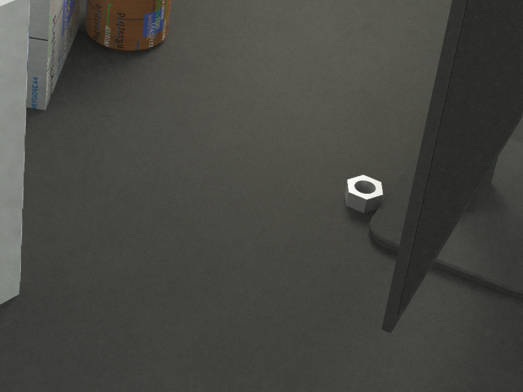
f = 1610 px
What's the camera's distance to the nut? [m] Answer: 1.5
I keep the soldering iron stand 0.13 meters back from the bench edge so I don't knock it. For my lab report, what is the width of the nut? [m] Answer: 0.03
